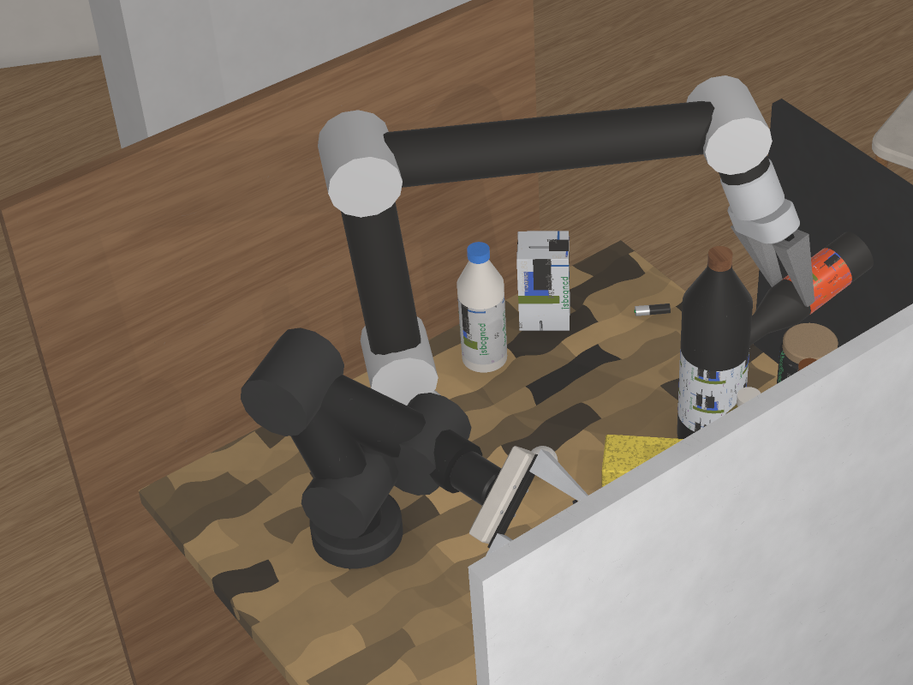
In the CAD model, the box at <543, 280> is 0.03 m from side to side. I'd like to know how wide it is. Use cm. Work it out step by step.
Physical size ~ 3.0 cm (as stated)
So the width is 3.0 cm.
